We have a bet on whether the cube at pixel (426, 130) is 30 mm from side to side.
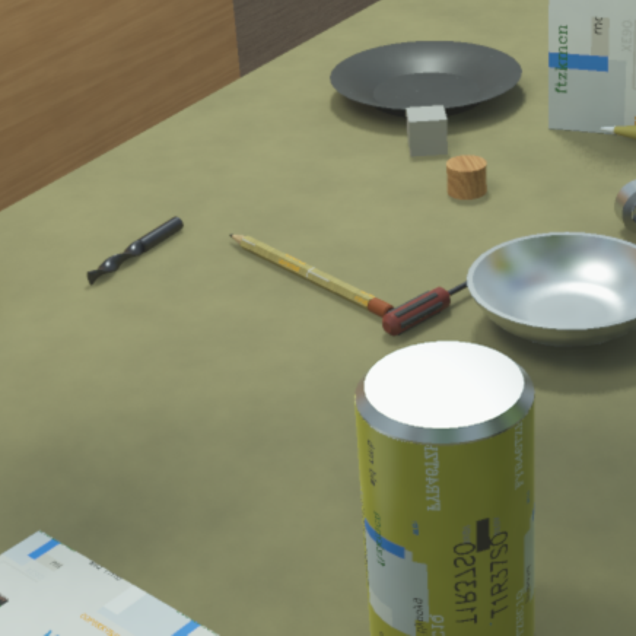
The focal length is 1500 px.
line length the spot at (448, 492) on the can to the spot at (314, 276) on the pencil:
353 mm
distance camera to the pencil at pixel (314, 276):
868 mm
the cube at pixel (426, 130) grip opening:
27 mm
